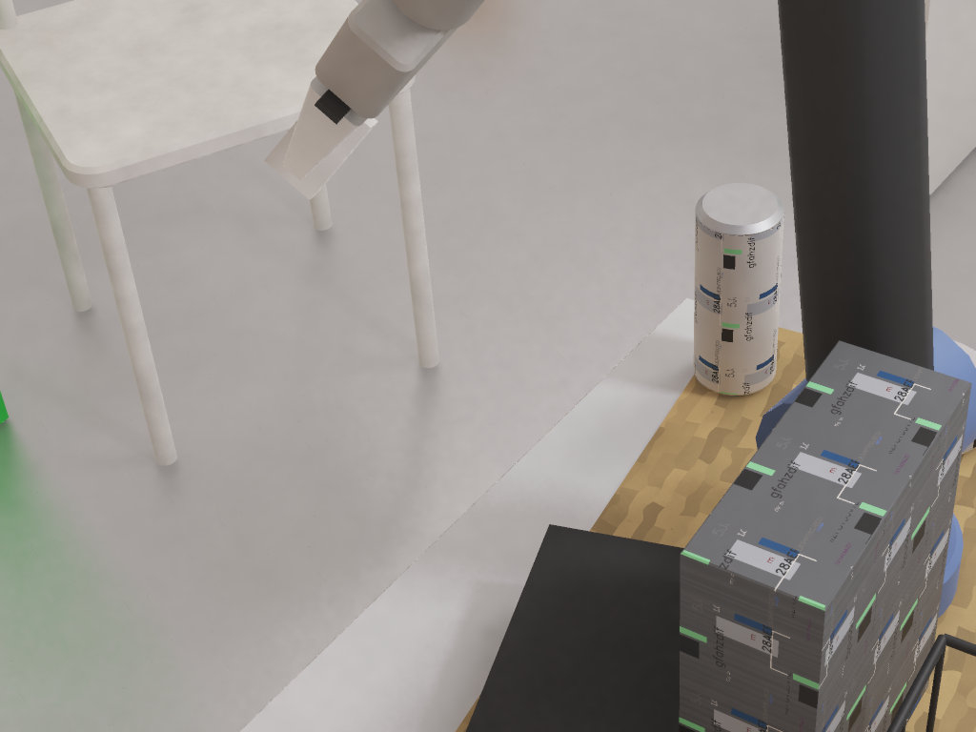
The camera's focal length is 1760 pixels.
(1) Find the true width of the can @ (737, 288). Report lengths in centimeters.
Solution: Around 5.2 centimeters
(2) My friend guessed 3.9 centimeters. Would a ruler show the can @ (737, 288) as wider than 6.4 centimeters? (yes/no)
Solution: No
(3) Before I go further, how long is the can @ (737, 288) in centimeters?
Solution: Around 13.9 centimeters
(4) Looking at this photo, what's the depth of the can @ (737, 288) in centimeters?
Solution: Around 106.8 centimeters
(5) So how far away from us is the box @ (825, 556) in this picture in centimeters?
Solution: Around 72.5 centimeters
